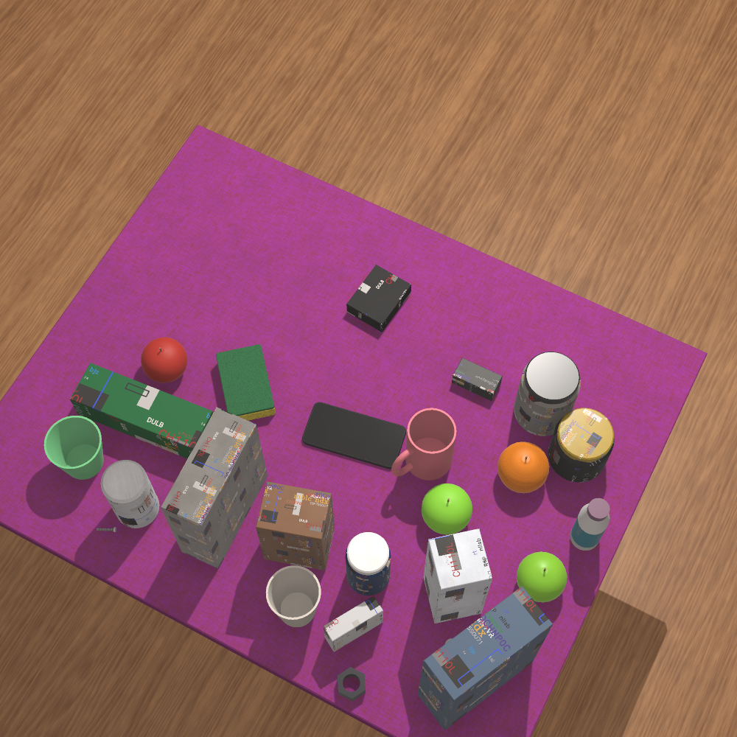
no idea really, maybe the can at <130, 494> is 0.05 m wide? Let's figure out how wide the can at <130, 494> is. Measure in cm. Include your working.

Depth ≈ 177.9 cm
Edge pixels: (109, 504), (150, 484)
Size in pixels = √((150 − 109)² + (504 − 484)²) = 46 px
Focal length ≈ 1250 px
True size = depth × size in pixels / focal length = 177.9 × 46 / 1250 = 6.5 cm
